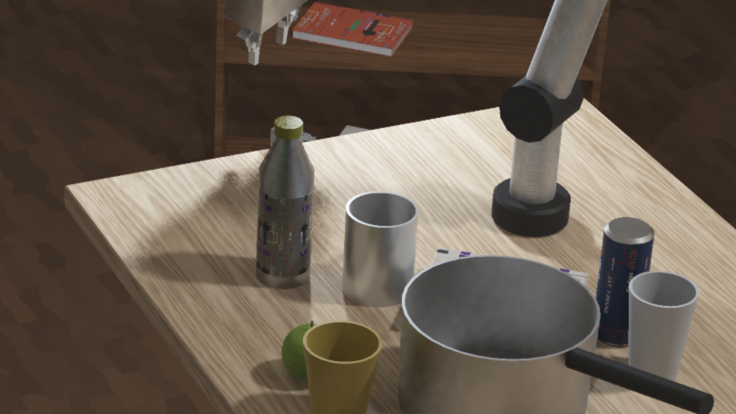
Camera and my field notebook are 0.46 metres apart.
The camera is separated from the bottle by 2.63 metres.
